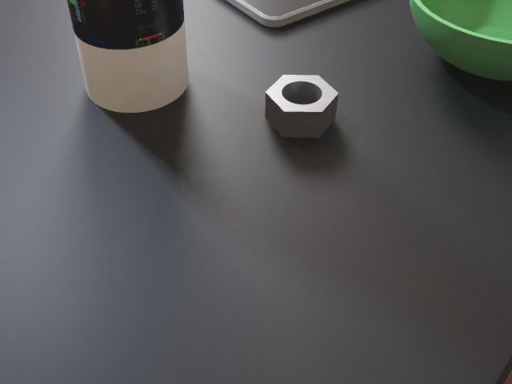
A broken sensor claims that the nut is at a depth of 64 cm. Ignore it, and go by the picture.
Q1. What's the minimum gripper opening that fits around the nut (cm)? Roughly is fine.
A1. 4 cm or so.

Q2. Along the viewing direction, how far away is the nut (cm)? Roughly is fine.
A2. Roughly 30 cm from the viewpoint.

